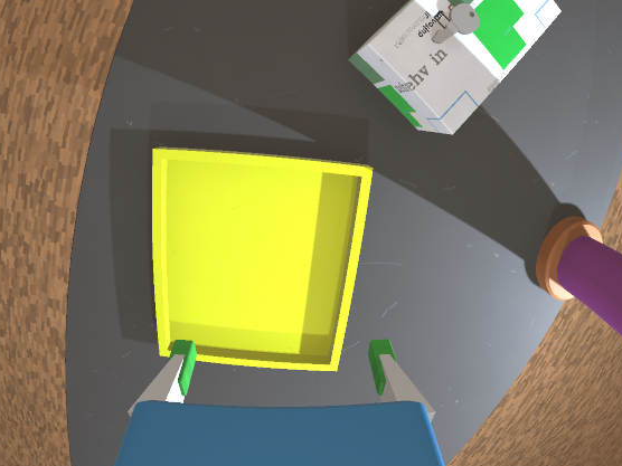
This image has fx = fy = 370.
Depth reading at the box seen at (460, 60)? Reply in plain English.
The depth of the box seen at (460, 60) is 0.206 meters.
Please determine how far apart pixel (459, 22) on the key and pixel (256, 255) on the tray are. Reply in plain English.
The segment joining pixel (459, 22) on the key and pixel (256, 255) on the tray has a length of 0.234 meters.
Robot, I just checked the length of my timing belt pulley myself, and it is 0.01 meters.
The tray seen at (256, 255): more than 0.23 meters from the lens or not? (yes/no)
yes
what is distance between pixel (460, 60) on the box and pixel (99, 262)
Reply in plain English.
The direct distance between pixel (460, 60) on the box and pixel (99, 262) works out to 0.335 meters.
